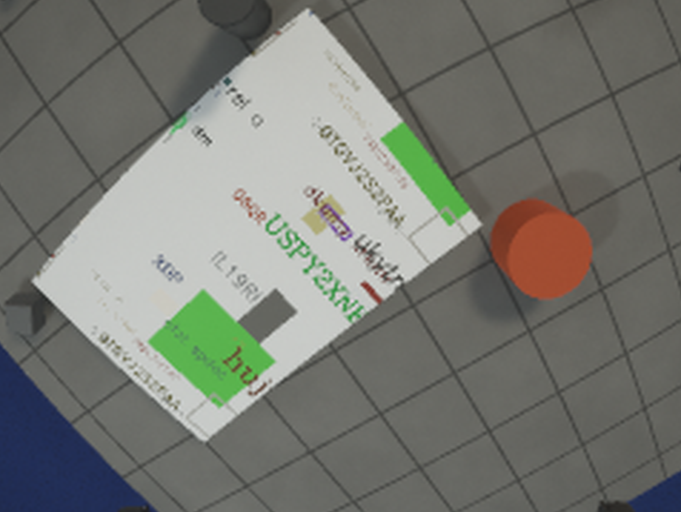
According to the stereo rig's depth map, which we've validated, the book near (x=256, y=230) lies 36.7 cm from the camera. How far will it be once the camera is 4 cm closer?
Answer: Going by the figure you gave, it's 32.7 cm.
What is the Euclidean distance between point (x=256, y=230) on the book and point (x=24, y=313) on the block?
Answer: Straight line: 18.1 cm.
